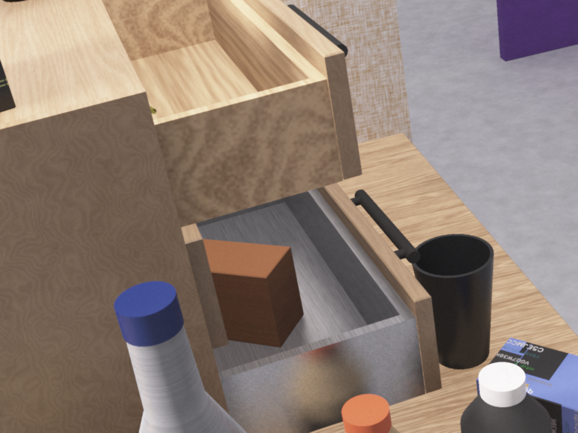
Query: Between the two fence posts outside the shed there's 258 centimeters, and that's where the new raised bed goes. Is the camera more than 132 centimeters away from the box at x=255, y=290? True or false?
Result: false
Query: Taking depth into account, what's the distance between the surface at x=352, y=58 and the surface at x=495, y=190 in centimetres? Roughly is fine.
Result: about 161 centimeters
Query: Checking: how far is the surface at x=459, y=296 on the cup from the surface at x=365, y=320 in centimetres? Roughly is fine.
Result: about 9 centimeters
